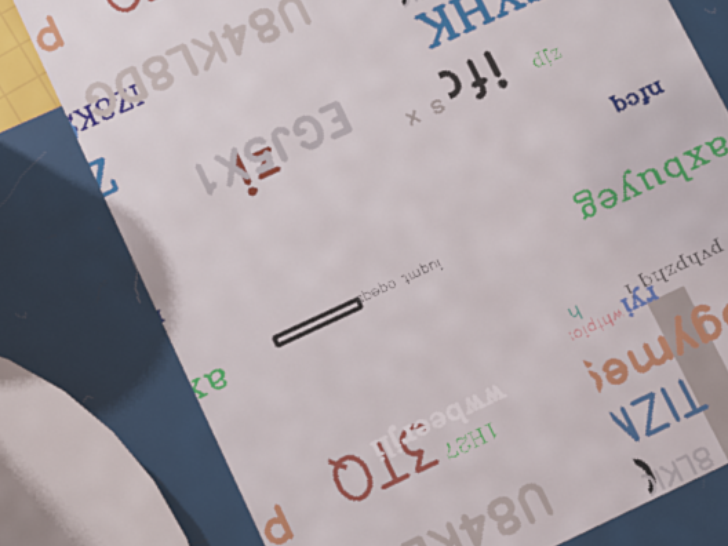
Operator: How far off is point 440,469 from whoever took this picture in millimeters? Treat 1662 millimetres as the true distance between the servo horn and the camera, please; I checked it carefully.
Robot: 781 millimetres
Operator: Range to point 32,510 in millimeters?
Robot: 769 millimetres
